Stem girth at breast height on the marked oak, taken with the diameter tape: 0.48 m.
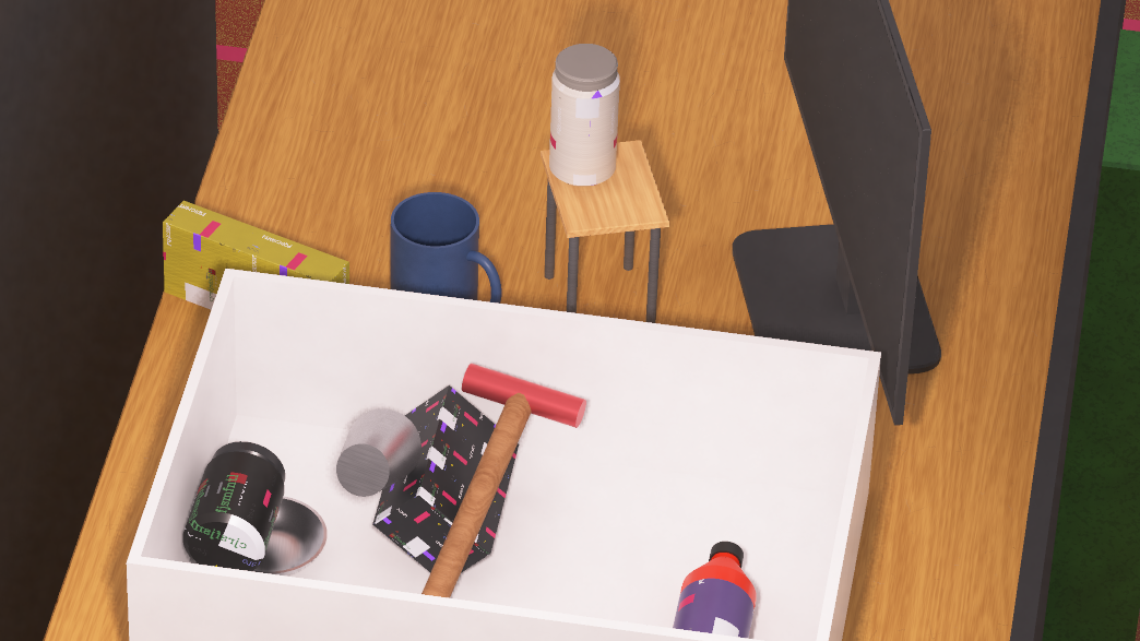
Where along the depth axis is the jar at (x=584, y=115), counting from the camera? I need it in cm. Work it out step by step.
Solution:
Actual size ~ 13.6 cm
Edge pixels: (582, 186), (587, 44)
Apparent size = sqrt((587 - 582)**2 + (186 - 44)**2) = 142 px
Focal length ~ 5160 px
Depth = focal length * actual size / apparent size = 5160 * 13.6 / 142 = 494.2 cm
